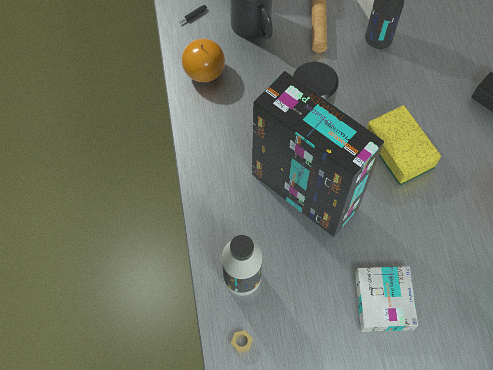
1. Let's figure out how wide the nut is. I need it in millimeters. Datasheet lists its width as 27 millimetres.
27
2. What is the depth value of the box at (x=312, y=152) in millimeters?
913
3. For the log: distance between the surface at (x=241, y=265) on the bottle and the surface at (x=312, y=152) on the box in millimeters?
180
